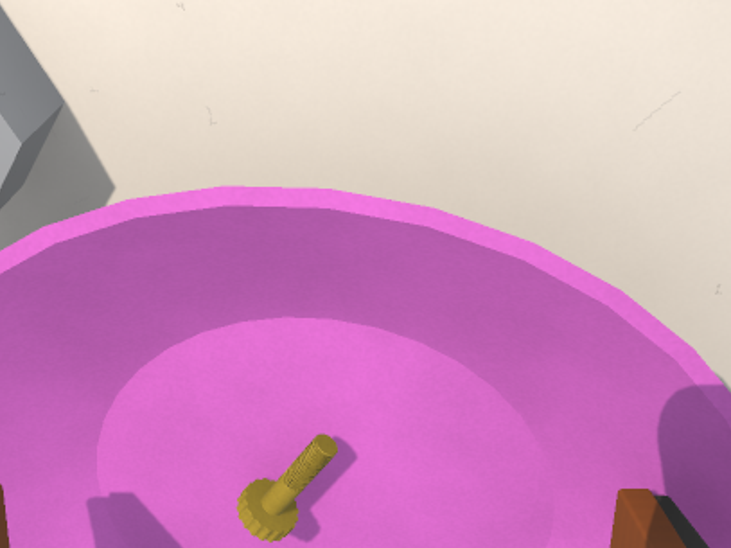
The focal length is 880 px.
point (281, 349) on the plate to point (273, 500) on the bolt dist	0.031 m
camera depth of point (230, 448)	0.172 m
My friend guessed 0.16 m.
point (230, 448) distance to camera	0.172 m
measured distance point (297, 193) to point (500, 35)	0.039 m
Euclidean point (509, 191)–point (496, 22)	0.027 m
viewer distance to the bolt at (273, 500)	0.166 m
